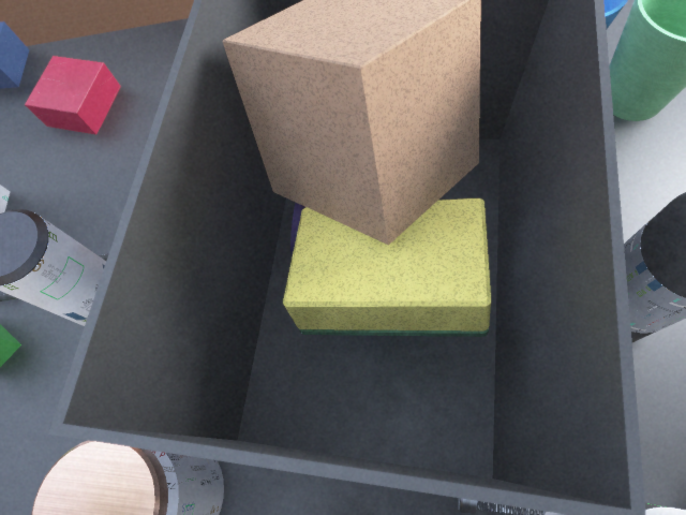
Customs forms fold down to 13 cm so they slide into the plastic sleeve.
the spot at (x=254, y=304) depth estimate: 38.6 cm
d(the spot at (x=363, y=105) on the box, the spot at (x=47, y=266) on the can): 23.5 cm
